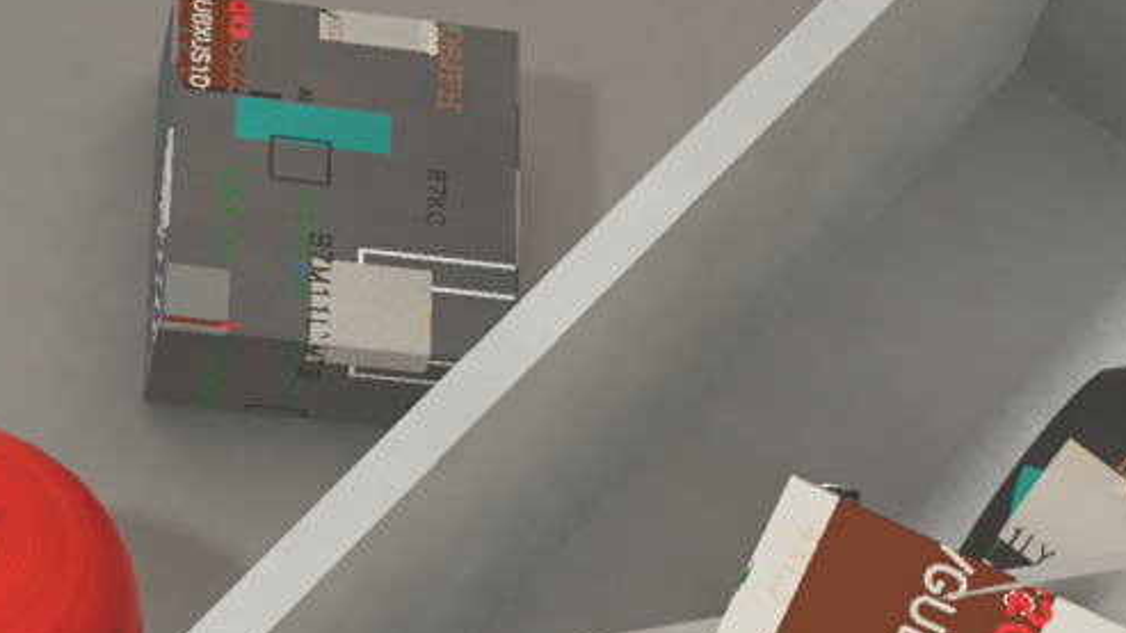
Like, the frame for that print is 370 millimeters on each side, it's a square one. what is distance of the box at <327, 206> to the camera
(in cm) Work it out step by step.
Actual span ≈ 7.2 cm
Edge pixels: (153, 194), (516, 232)
Apparent span = √((516 − 153)² + (232 − 194)²) = 365 px
Focal length ≈ 5210 px
Distance from the camera = focal length × actual span / apparent span = 5210 × 7.2 / 365 = 102.8 cm
